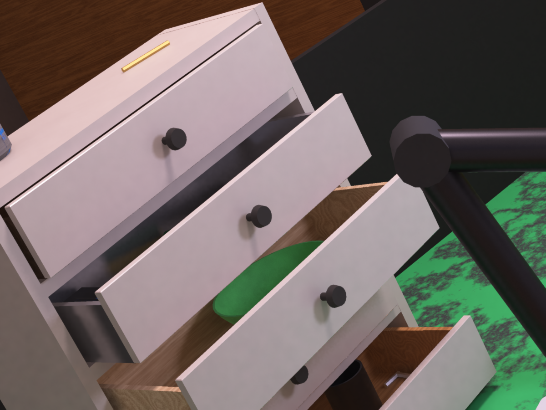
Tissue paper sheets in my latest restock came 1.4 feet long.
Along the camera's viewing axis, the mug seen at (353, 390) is 5.9 feet out.
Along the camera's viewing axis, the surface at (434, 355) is 5.7 feet out.
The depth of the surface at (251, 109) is 5.7 feet.
